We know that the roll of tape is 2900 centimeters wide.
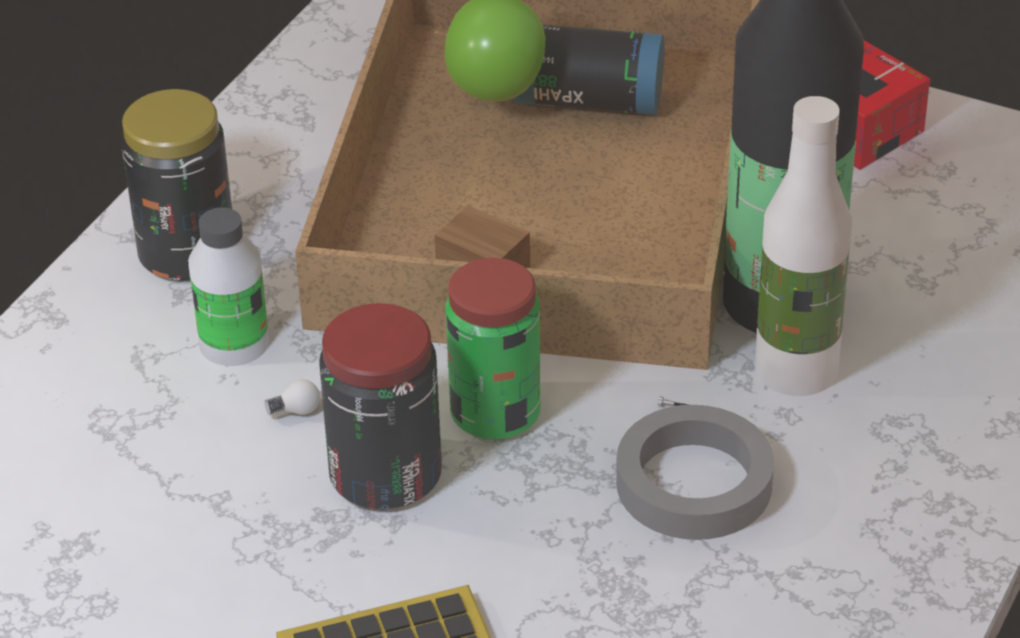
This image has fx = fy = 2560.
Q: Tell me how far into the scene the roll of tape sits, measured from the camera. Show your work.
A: 2900 centimeters can't be right, so I'll go by the picture.
True size ~ 10.6 cm
Edges: (617, 466), (772, 477)
Size in the image = sqrt((772 - 617)**2 + (477 - 466)**2) = 155 px
Depth = focal length * true size / size in the image = 2560 * 10.6 / 155 = 175.1 cm
